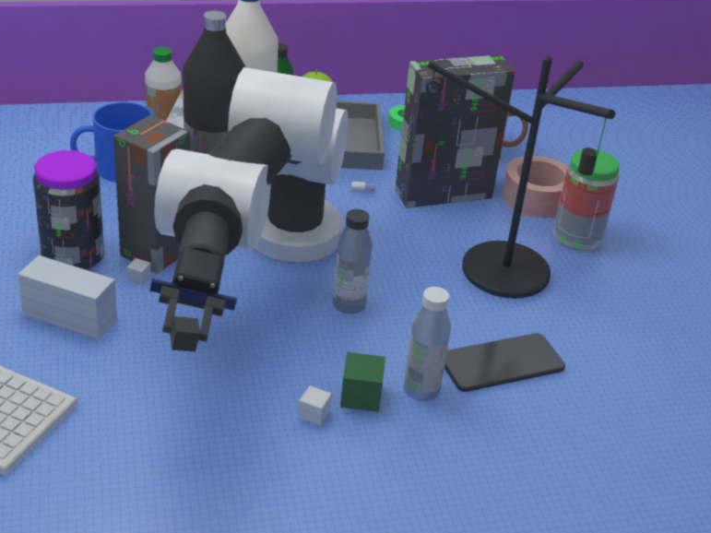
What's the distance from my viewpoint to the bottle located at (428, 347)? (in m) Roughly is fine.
1.3
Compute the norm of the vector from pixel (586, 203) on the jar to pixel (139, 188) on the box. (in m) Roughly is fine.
0.6
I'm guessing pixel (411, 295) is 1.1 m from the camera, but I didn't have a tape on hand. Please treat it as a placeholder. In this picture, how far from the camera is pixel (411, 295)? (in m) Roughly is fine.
1.5
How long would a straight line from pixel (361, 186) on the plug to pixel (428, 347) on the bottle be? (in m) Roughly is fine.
0.5
